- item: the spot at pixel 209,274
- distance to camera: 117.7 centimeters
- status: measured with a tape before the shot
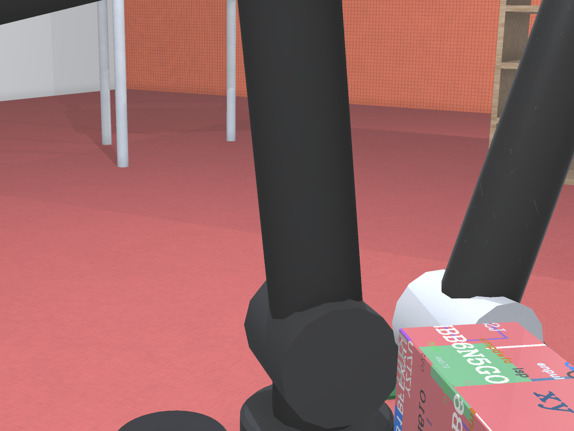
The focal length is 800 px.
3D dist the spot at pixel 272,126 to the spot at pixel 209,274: 60.6 centimeters
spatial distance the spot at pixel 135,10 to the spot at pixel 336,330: 375.8 centimeters
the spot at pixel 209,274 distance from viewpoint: 117.7 centimeters
